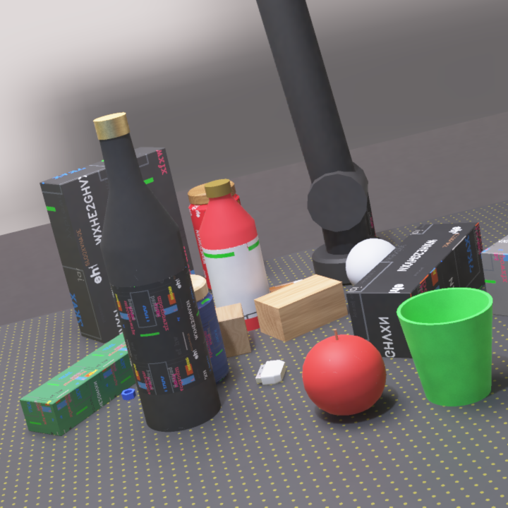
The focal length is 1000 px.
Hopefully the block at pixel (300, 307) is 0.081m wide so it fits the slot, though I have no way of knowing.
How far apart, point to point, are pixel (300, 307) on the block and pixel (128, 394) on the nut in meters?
Approx. 0.215m.
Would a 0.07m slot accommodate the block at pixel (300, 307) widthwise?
Yes.
